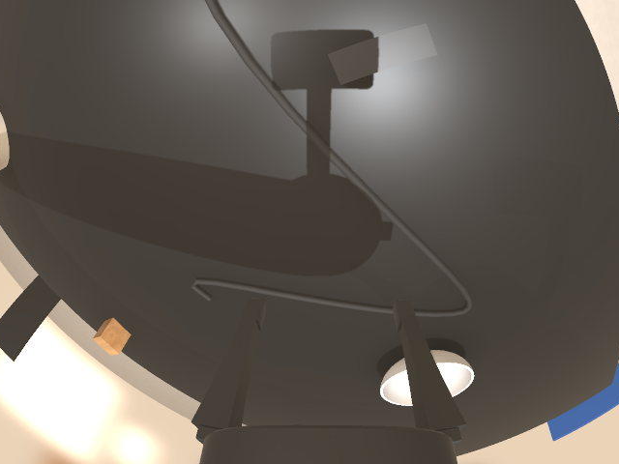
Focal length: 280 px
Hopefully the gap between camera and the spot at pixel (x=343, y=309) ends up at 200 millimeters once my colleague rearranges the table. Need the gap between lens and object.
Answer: approx. 255 millimeters
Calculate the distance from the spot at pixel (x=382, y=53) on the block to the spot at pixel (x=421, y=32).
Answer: approx. 26 millimeters
